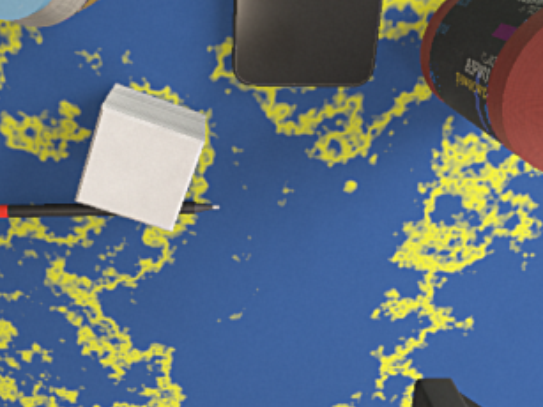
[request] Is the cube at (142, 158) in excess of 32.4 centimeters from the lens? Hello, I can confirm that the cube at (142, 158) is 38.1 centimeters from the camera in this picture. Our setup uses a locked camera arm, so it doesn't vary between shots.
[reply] yes
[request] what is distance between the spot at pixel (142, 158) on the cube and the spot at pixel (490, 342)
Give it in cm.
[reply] I get 34.6 centimeters.
